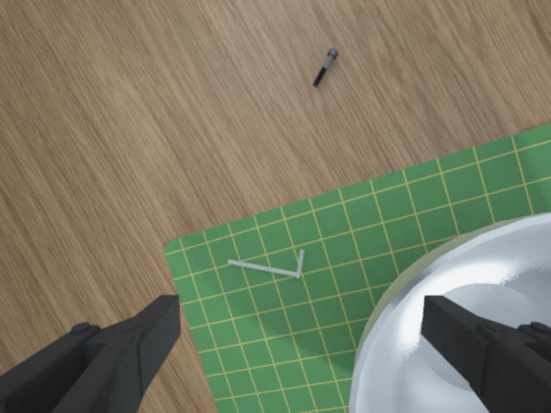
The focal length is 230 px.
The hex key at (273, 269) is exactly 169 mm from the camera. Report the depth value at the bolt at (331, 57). 148 mm
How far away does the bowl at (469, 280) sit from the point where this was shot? 147 mm
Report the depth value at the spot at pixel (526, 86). 137 mm
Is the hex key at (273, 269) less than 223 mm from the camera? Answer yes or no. yes
